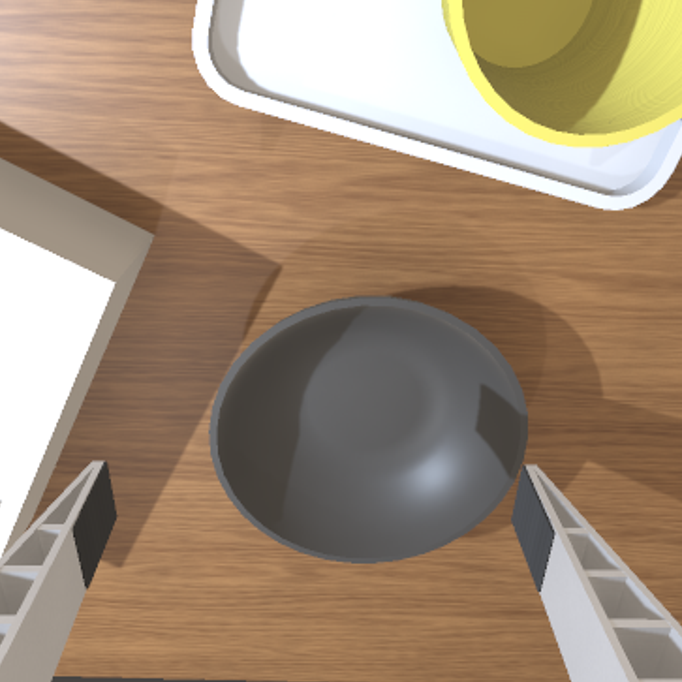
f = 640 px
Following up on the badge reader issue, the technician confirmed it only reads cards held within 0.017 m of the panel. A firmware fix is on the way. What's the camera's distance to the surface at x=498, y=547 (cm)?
32.6 cm
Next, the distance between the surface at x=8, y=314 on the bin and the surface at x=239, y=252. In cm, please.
10 cm
